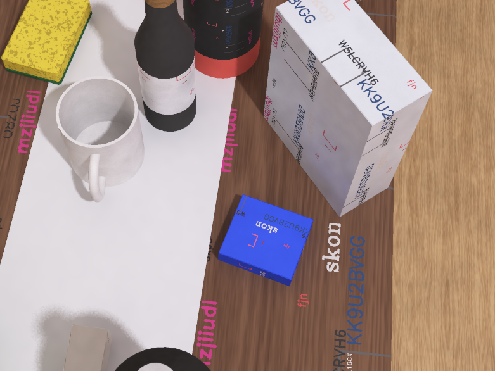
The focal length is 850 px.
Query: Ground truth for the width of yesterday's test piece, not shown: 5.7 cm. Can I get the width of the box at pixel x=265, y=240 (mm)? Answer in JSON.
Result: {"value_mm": 79}
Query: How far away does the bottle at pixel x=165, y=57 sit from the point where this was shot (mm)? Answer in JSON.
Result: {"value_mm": 835}
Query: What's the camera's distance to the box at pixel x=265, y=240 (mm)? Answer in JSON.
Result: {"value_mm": 889}
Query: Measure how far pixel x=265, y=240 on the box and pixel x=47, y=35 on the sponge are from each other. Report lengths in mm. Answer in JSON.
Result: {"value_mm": 352}
